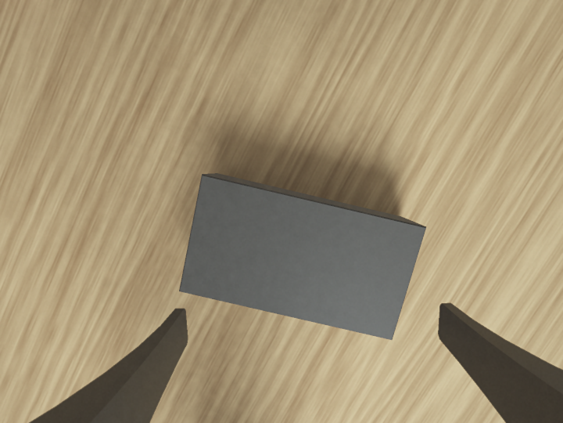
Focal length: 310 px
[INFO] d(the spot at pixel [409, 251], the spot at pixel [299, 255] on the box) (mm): 63
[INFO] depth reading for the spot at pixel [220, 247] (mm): 180
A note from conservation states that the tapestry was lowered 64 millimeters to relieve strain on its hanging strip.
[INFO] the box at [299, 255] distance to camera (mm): 180
